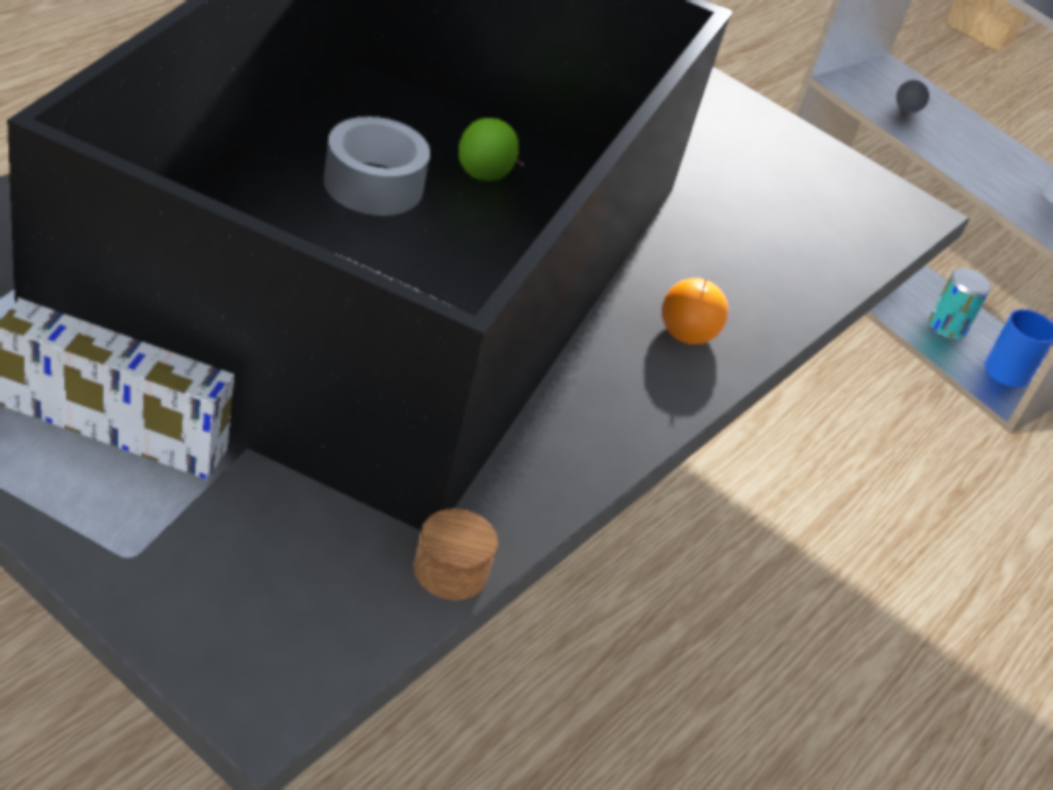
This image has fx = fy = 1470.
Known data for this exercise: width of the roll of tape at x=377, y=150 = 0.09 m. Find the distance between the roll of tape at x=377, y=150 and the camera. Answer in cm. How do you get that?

Physical size = 9.0 cm (given)
Opposite edges: (326, 158), (425, 174)
Apparent size = √((425 − 326)² + (174 − 158)²) = 100 px
Depth = focal length × physical size ÷ apparent size = 1470 × 9.0 ÷ 100 = 132.3 cm
